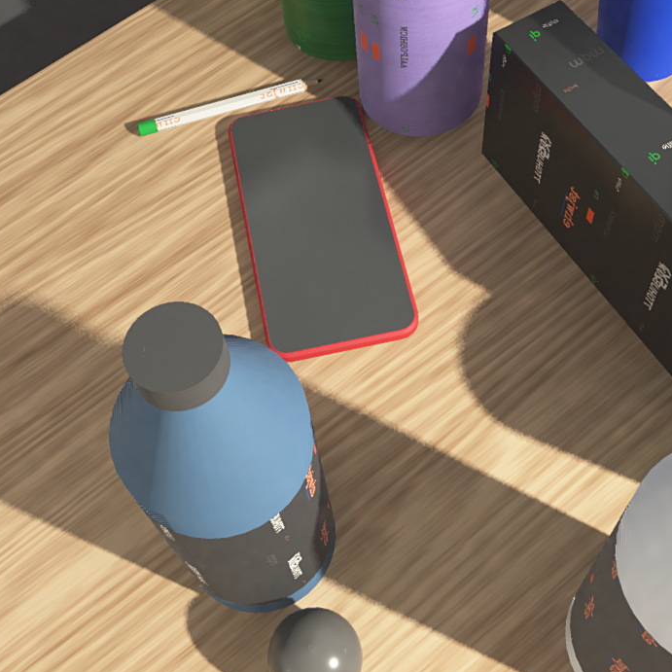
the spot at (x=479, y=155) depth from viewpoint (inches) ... 21.2
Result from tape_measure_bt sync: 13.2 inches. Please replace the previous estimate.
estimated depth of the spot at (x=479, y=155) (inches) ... 13.2
